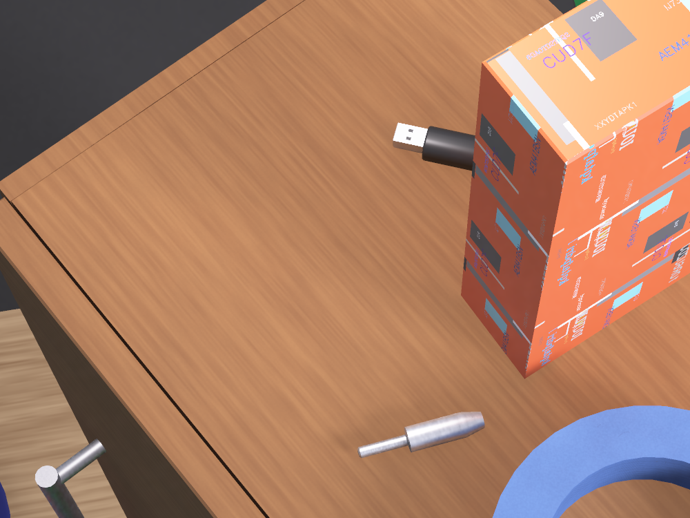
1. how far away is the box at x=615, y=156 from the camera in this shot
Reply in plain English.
I'd say 18 inches.
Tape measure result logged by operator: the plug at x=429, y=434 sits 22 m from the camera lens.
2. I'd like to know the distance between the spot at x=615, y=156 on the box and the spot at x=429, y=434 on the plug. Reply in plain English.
About 5.9 inches apart.
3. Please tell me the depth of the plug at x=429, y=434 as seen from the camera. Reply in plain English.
About 22.3 inches, going by the photo. Is 22 m a typo?
